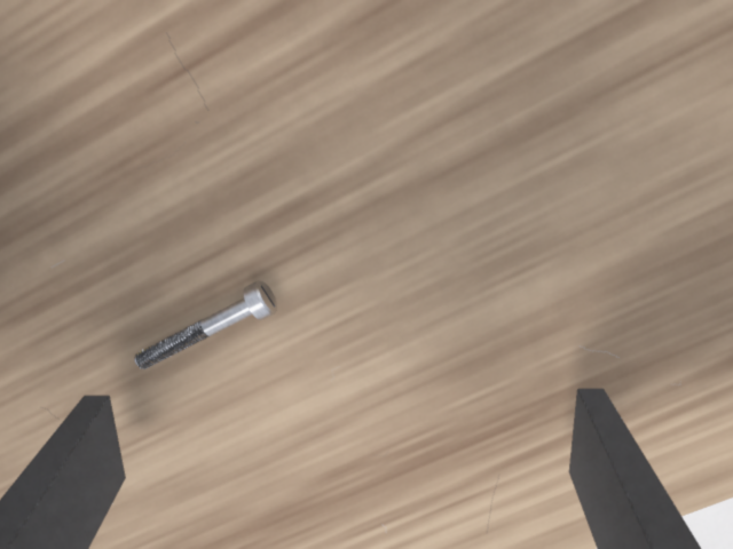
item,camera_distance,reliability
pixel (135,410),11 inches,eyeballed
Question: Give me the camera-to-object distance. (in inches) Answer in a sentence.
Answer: Pixel (135,410) sits 6.3 inches from the camera.

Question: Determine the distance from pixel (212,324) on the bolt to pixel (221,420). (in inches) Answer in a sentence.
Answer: In the real scene, pixel (212,324) on the bolt and pixel (221,420) are separated by 1.1 inches, point to point.

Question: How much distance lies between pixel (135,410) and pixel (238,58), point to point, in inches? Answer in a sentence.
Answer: A straight line from pixel (135,410) to pixel (238,58) would be 3.2 inches long.

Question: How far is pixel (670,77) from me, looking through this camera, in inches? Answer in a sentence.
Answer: The camera sees pixel (670,77) at a depth of 5 inches.

